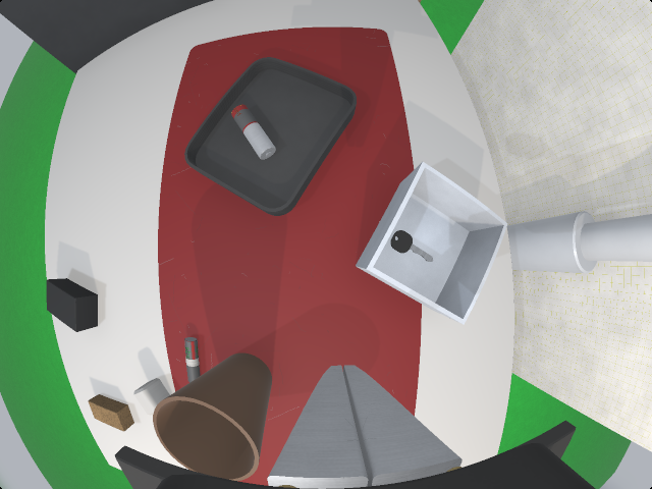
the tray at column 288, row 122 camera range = 240 mm
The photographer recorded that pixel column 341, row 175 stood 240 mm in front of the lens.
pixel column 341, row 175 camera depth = 240 mm
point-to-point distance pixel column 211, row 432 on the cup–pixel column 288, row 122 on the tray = 304 mm
